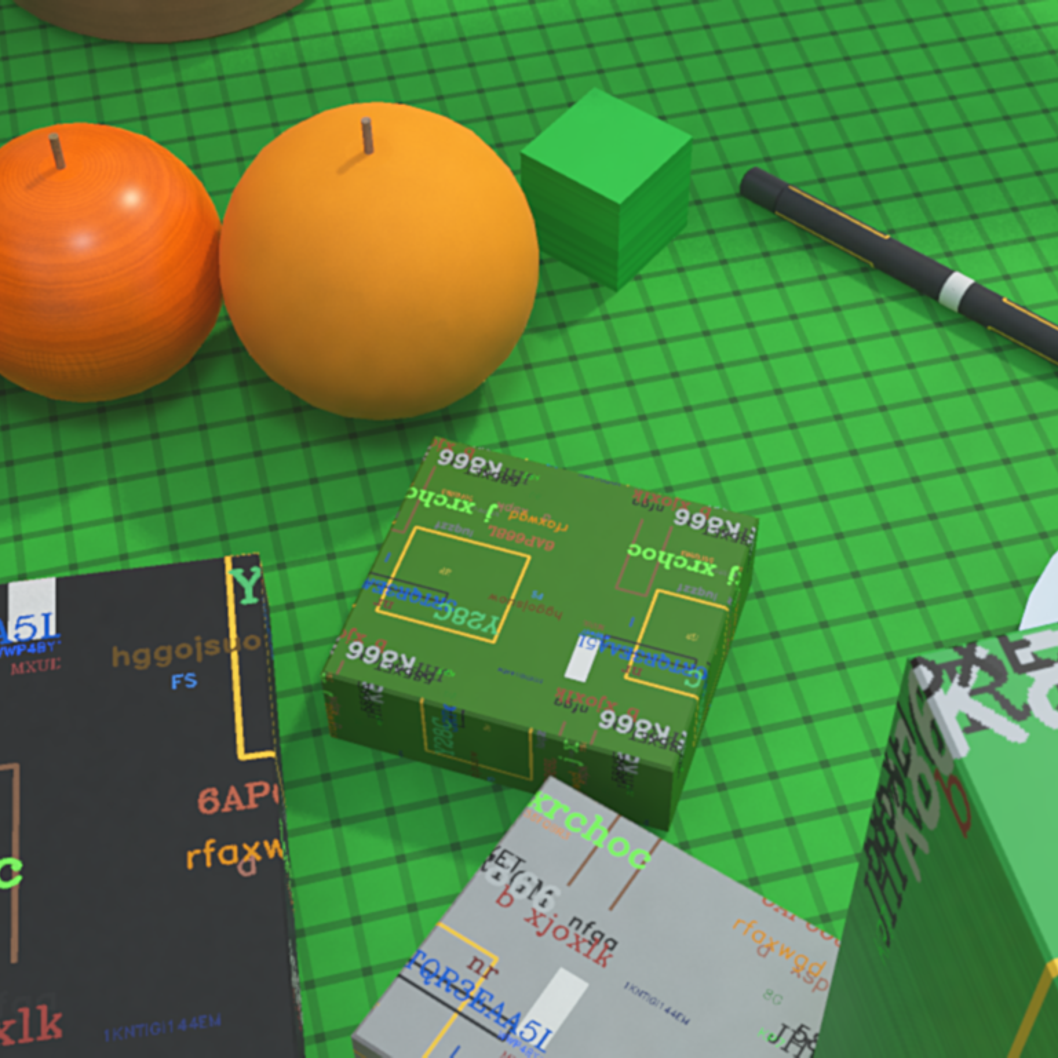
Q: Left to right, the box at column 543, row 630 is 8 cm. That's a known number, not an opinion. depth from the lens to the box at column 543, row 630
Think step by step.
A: Real size: about 8.0 cm (from the question)
Opposite edges: (367, 577), (720, 677)
Apparent size = sqrt((720 - 367)^2 + (677 - 577)^2) = 367 px
Focal length: about 2050 px
Distance = focal length * real size / apparent size = 2050 * 8.0 / 367 = 44.7 cm
